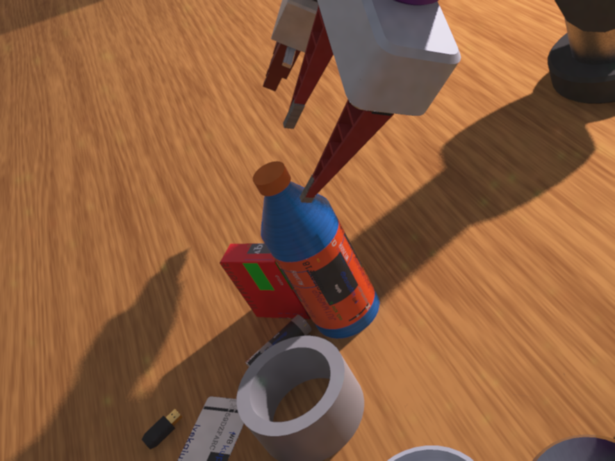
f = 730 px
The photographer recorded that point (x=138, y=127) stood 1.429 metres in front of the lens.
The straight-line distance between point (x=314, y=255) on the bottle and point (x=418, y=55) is 0.325 metres.
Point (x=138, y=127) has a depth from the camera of 1.429 metres.
